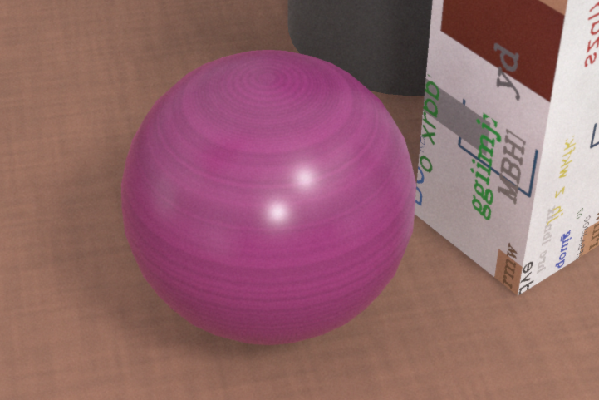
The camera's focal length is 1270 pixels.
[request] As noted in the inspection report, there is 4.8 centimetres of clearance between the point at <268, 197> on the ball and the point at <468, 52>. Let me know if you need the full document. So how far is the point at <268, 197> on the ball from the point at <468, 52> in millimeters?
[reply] The point at <268, 197> on the ball and the point at <468, 52> are 48 mm apart.
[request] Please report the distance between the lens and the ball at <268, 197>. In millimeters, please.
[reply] In camera coordinates, the ball at <268, 197> has a depth of 192 mm.
